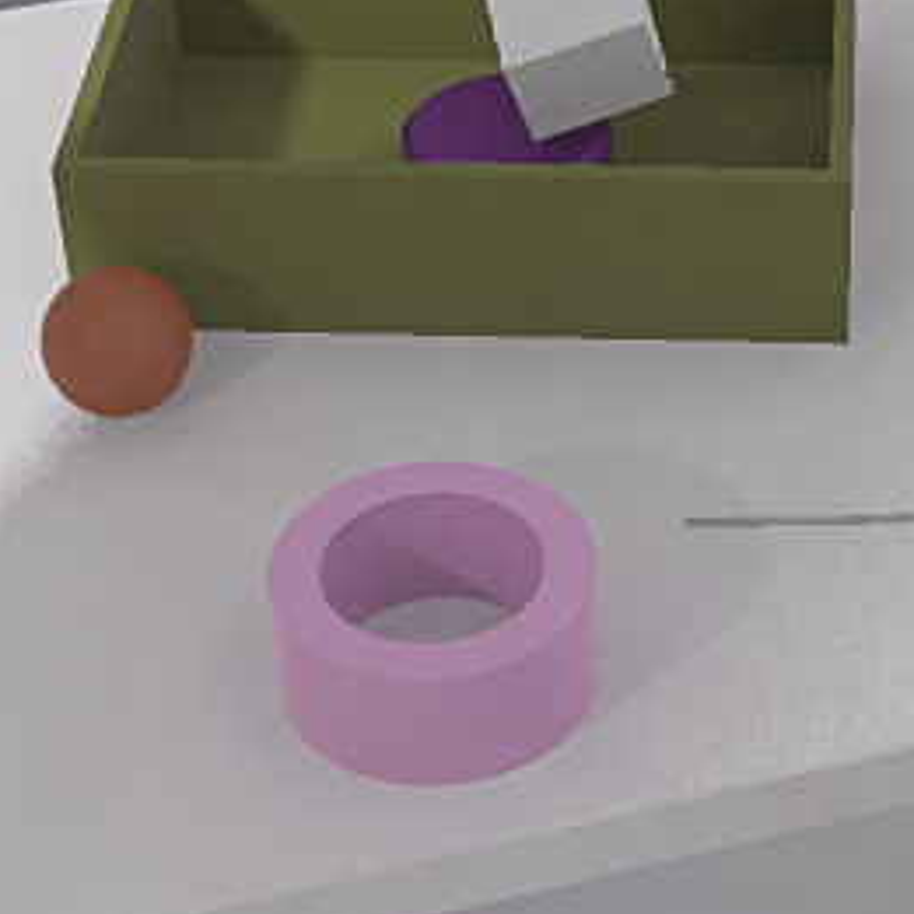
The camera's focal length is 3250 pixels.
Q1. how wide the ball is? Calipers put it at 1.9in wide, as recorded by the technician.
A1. 1.9in

